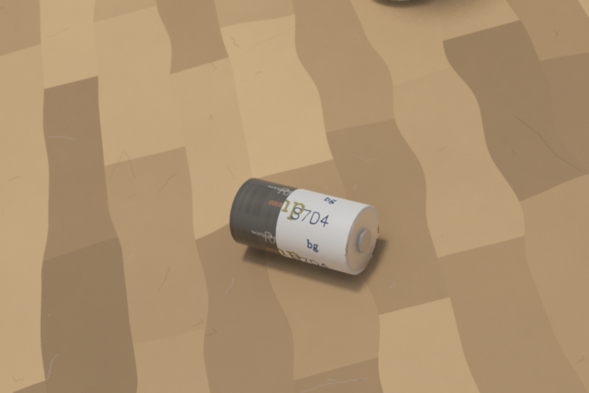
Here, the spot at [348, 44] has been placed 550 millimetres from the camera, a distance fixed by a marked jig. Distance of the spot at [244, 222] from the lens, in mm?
465 millimetres
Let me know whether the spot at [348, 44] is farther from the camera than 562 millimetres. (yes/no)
No
